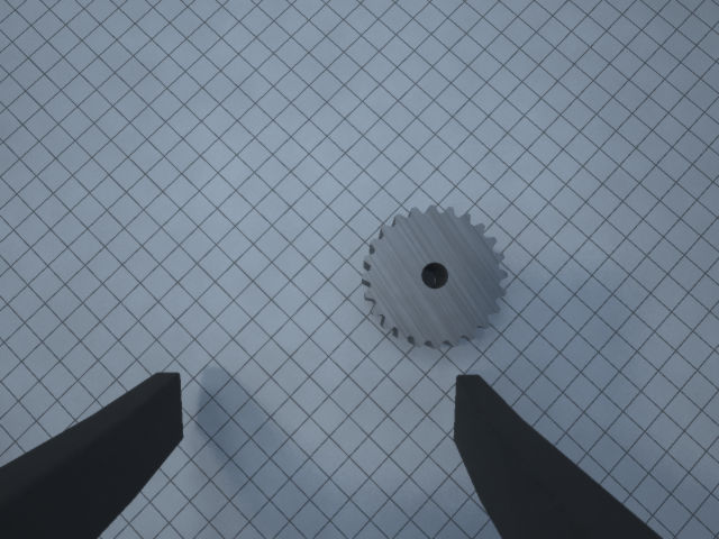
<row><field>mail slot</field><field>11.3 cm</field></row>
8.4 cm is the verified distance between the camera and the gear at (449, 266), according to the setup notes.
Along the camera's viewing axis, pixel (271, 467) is 9.3 cm out.
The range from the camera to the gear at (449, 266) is 8.4 cm.
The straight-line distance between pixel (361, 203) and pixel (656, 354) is 8 cm.
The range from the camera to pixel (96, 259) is 9.9 cm.
